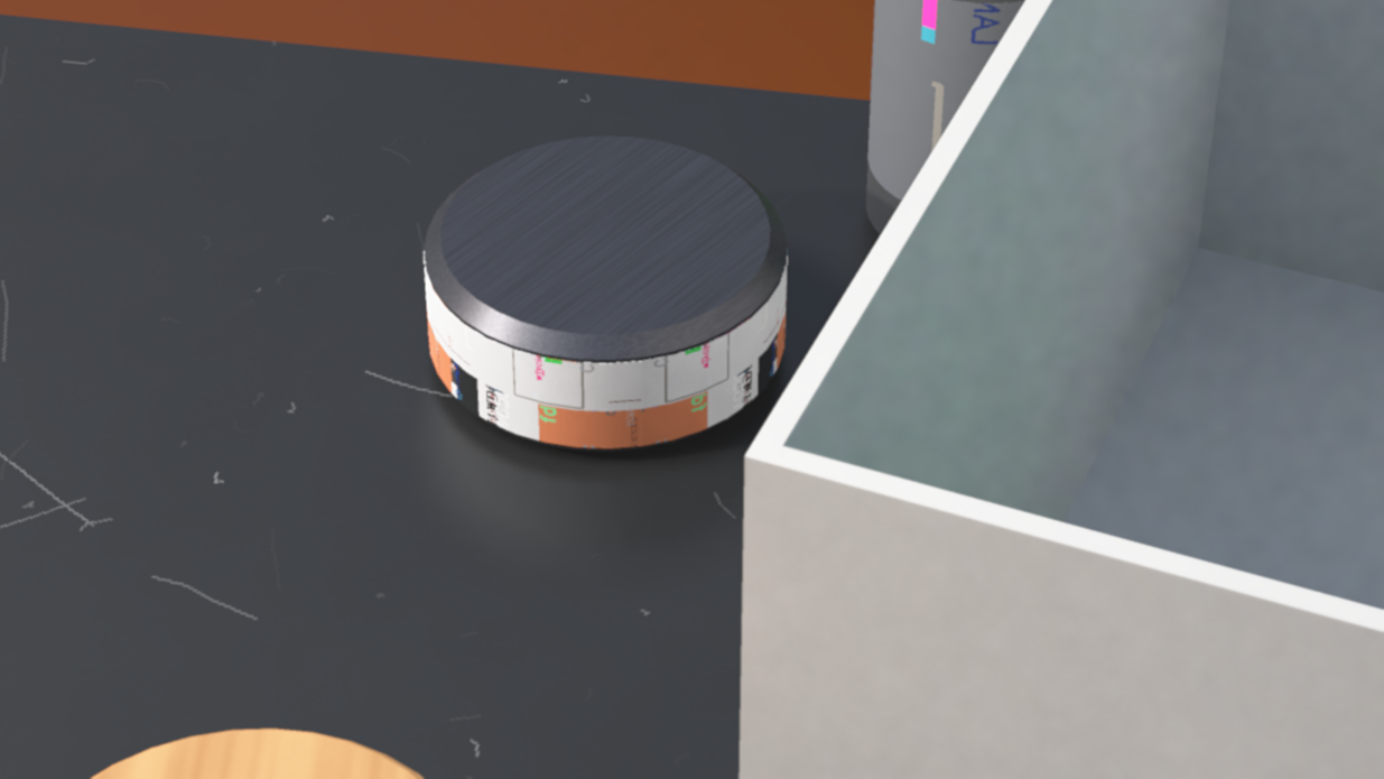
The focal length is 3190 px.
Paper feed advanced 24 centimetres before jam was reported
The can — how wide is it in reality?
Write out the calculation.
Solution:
Depth ≈ 73.6 cm
Opposite edges: (426, 294), (786, 294)
Apparent size = 786 - 426 = 360 px
Actual size = depth * apparent size / focal length = 73.6 * 360 / 3190 = 8.3 cm
